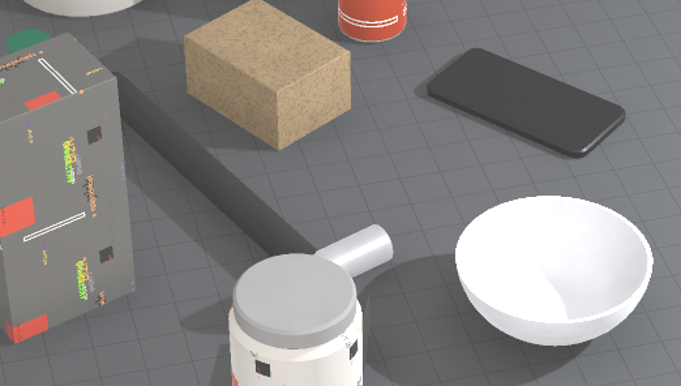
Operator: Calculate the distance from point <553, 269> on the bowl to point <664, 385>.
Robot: About 0.13 m
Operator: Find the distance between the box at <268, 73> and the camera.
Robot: About 1.7 m
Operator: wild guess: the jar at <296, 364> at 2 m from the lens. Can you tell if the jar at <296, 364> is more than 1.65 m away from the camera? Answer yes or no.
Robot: No
